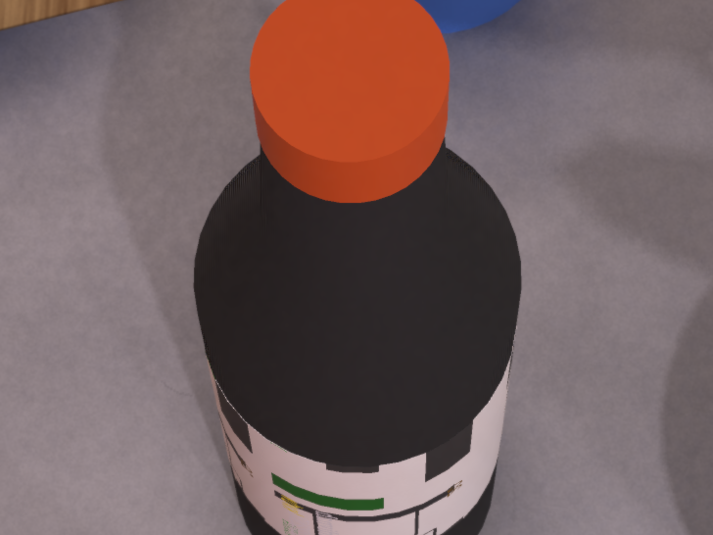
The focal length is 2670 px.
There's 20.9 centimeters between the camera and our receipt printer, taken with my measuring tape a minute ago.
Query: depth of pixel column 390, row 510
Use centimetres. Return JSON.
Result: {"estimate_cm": 53.1}
